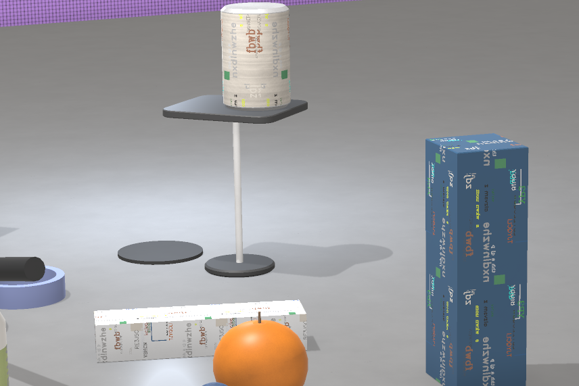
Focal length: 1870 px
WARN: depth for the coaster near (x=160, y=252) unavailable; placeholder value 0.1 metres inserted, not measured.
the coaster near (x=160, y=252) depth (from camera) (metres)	2.2
